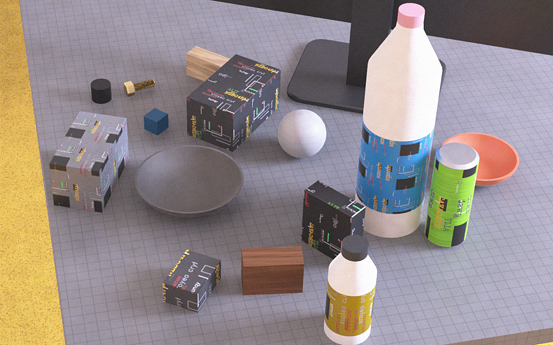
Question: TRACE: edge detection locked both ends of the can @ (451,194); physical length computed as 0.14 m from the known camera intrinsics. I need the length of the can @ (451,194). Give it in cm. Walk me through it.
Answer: Physical size ≈ 14.0 cm (your figure)
There's nothing to calculate: the length is 14.0 cm.
